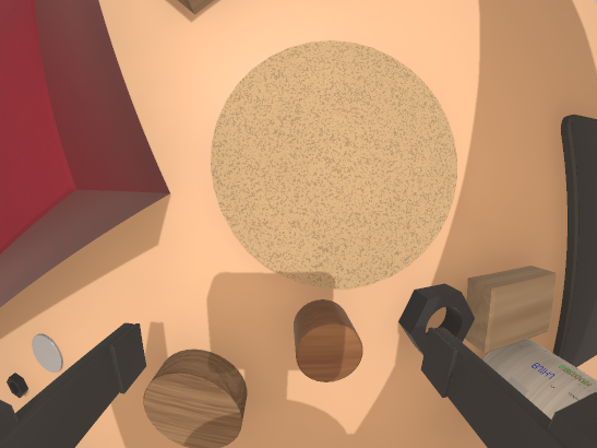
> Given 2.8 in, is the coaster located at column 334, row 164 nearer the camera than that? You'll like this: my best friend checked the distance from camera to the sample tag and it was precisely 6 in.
No.
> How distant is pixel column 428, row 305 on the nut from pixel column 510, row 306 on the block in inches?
1.5 in.
